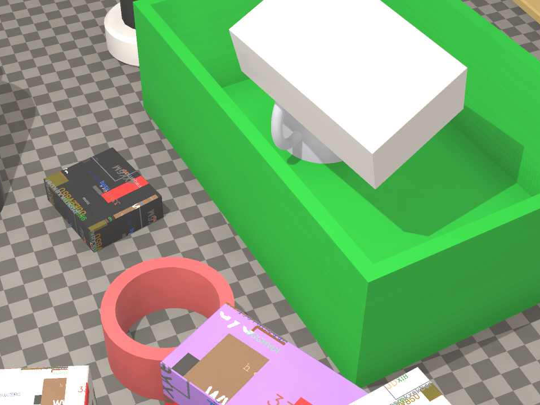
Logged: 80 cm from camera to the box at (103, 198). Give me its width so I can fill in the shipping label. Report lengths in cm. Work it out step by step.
Distance from the camera = 80.0 cm (your figure)
Endpoints: (64, 218), (143, 177)
Apparent span = sqrt((143 - 64)^2 + (218 - 177)^2) = 89 px
Focal length ≈ 950 px
True span = distance from the camera * apparent span / focal length = 80.0 * 89 / 950 = 7.5 cm
